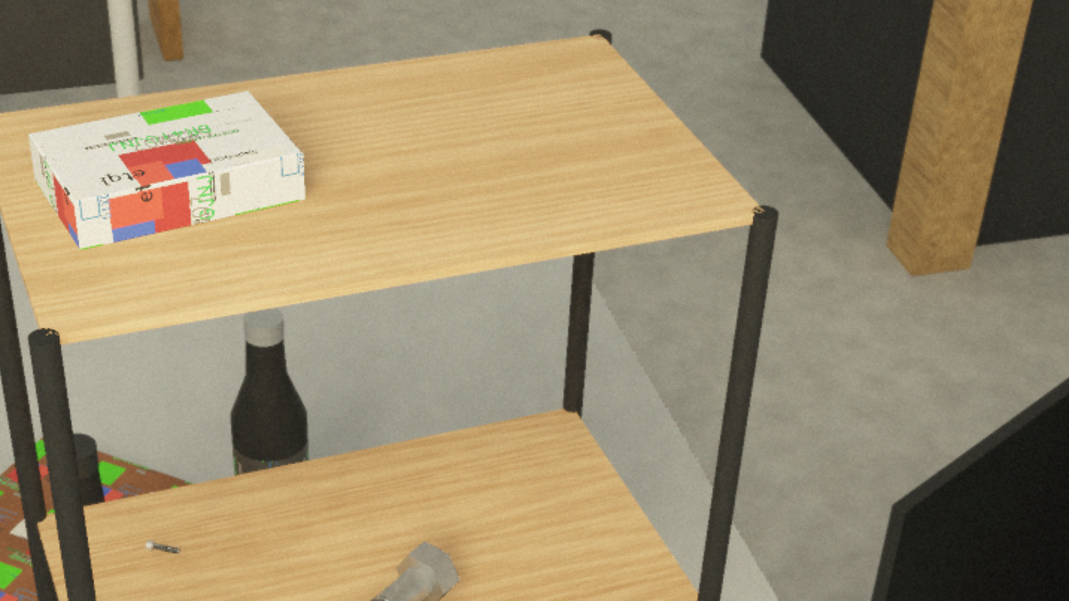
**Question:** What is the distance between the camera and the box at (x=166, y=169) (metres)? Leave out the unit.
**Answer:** 0.866

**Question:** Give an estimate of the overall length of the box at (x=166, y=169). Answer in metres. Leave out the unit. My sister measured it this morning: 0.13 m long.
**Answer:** 0.13

